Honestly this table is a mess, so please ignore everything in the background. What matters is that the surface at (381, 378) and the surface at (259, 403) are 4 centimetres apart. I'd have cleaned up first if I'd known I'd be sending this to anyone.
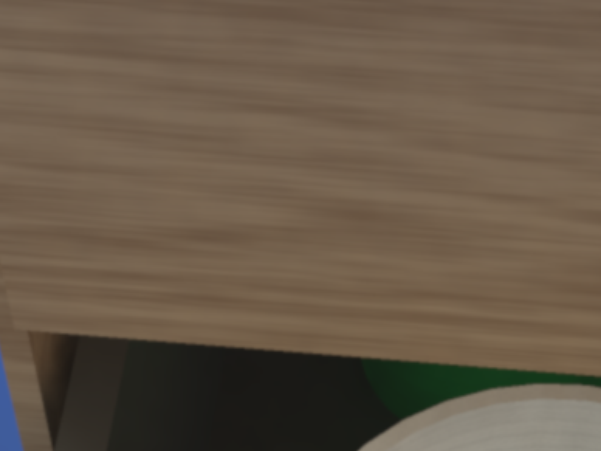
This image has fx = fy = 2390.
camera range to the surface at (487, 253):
44 centimetres
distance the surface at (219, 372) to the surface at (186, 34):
29 centimetres
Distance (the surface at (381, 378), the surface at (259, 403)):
4 centimetres
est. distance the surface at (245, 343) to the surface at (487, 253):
6 centimetres
